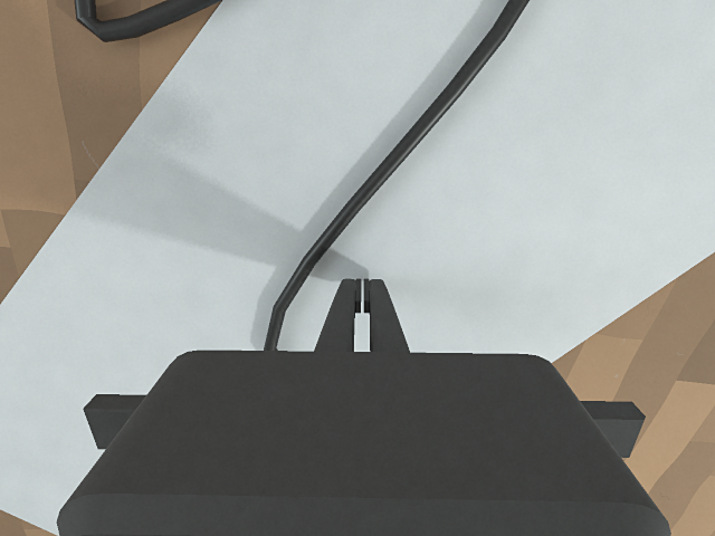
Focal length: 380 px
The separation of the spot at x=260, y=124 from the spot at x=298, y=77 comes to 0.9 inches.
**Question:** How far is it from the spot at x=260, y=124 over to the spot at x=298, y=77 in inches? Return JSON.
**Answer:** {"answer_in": 0.9}

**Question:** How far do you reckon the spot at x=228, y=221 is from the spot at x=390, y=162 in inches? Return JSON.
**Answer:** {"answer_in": 2.9}

